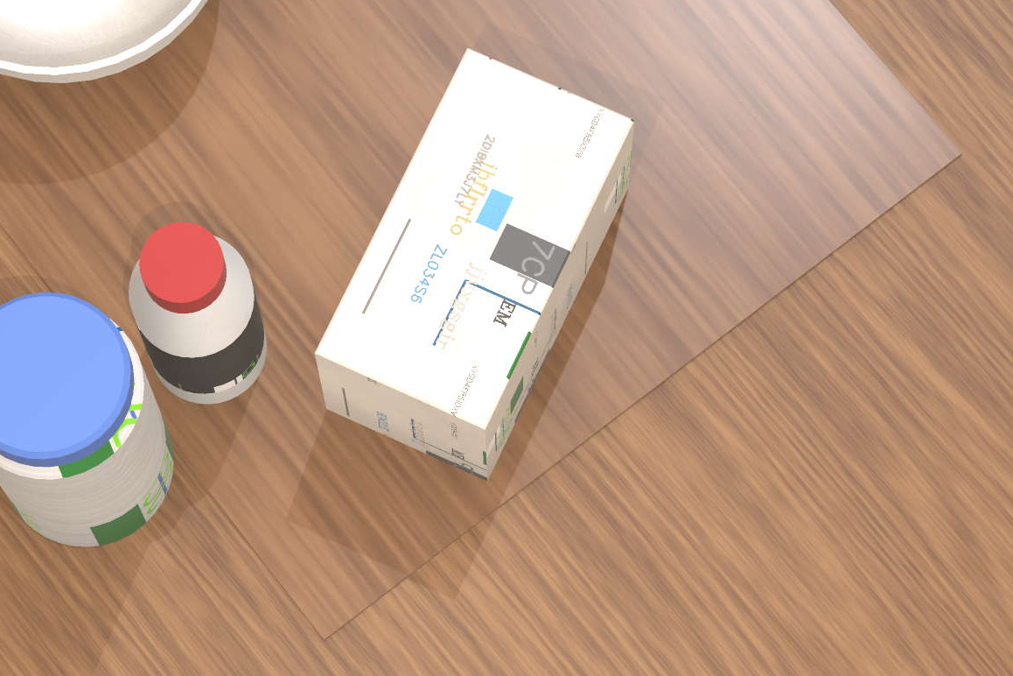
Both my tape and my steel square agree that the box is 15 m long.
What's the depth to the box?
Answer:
121.4 centimetres
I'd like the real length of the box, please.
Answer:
About 14.7 centimetres, going by the photo. Is 15 m a typo?
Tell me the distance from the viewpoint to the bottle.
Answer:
119.6 centimetres
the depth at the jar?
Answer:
114.5 centimetres
